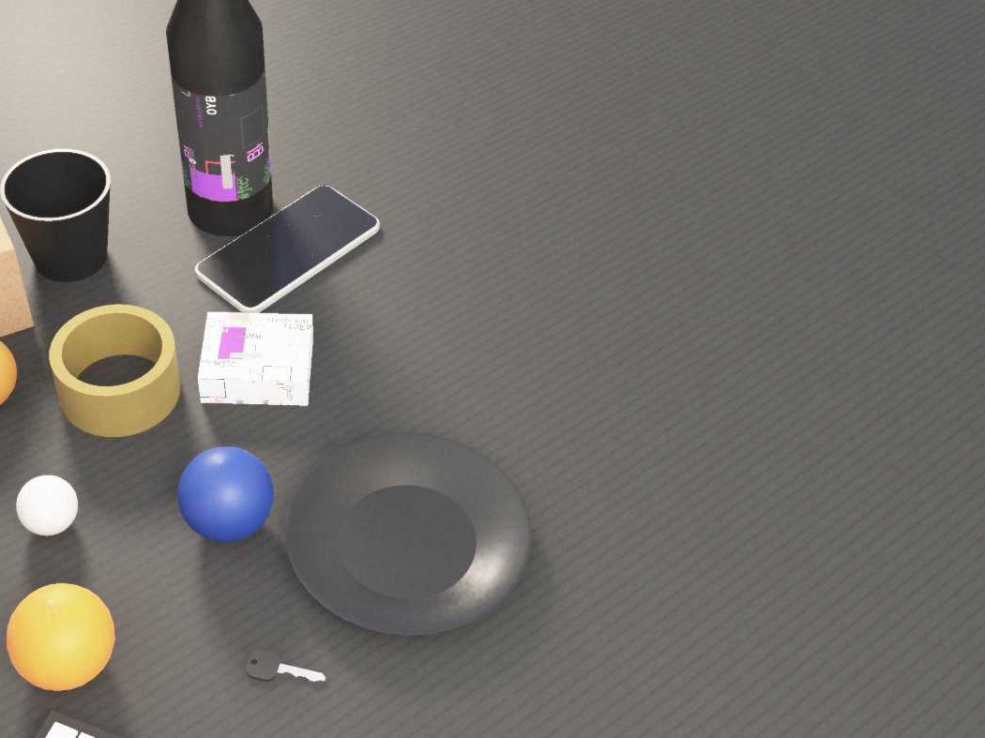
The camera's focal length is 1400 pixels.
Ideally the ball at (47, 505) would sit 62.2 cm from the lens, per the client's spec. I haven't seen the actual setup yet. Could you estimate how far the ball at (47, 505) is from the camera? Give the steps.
Real size ≈ 4.2 cm
Edge pixels: (16, 505), (77, 505)
Size in the image = 77 - 16 = 61 px
Distance = focal length * real size / size in the image = 1400 * 4.2 / 61 = 96.4 cm
